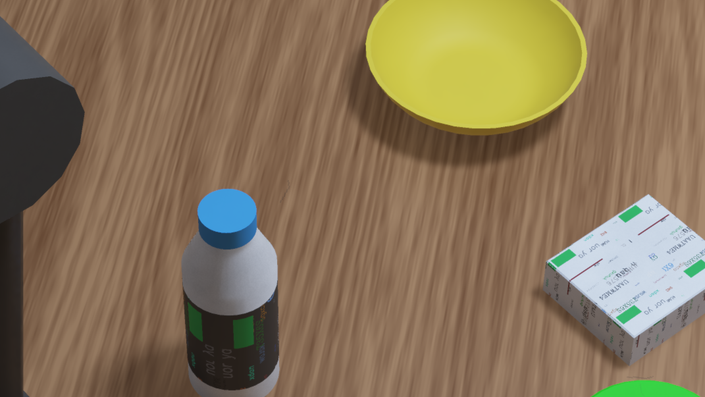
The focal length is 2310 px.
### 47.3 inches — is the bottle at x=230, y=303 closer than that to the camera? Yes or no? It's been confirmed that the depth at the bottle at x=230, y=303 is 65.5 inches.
no

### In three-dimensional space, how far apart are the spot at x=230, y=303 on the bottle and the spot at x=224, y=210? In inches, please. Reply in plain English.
I get 2.8 inches.

